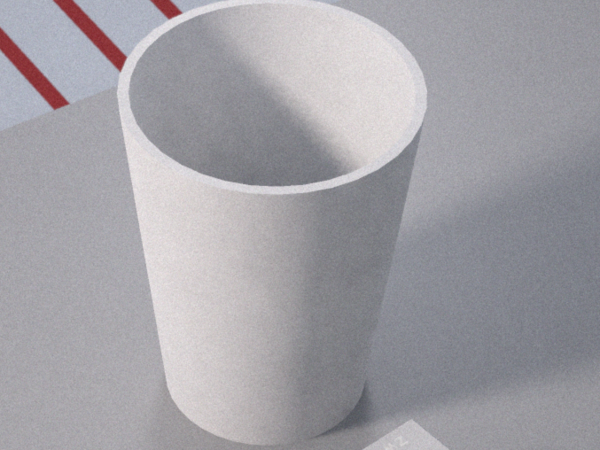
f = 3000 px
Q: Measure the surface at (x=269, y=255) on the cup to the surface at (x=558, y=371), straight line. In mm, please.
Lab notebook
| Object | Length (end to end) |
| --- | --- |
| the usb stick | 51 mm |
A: approx. 123 mm
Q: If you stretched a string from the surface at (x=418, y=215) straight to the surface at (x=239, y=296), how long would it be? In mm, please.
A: approx. 132 mm
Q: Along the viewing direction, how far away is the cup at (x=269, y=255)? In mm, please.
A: approx. 770 mm
